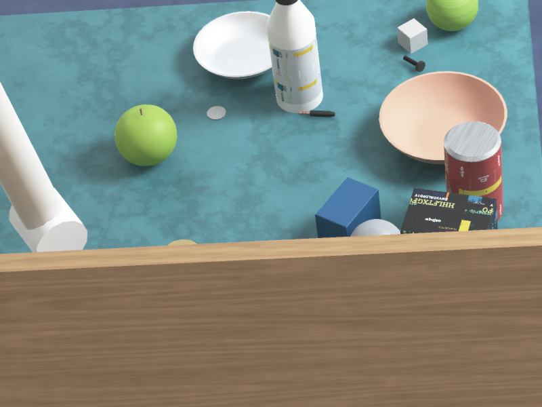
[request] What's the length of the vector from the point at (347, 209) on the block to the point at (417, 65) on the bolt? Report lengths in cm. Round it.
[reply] Roughly 30cm.
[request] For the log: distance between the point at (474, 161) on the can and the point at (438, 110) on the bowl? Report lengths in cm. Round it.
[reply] Roughly 24cm.
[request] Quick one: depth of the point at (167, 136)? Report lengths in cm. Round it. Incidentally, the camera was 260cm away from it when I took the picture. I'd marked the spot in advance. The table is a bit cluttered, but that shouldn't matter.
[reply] 260cm.
